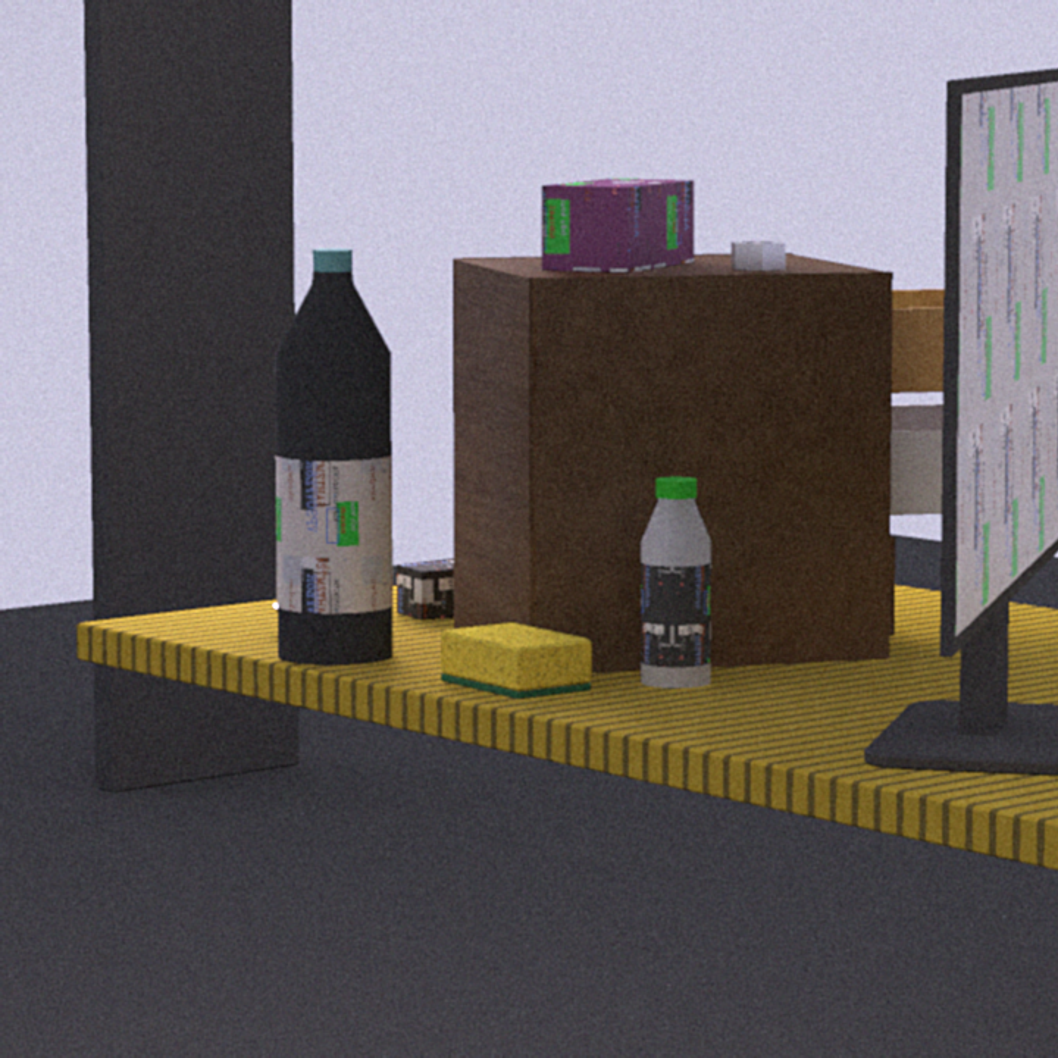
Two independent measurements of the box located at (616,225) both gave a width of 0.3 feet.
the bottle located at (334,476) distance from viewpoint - 13 feet.
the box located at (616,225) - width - 0.3 feet.
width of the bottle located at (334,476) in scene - 0.4 feet.
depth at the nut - 13.2 feet.
